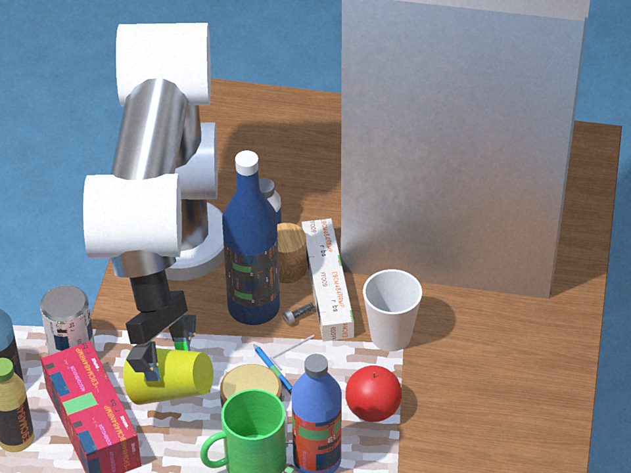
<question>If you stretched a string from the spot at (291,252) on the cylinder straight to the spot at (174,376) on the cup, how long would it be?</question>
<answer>roughly 0.32 m</answer>
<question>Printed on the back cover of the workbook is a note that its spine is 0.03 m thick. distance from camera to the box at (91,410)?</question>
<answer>Maybe 2.51 m.</answer>
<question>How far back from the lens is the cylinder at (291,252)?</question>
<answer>About 2.7 m.</answer>
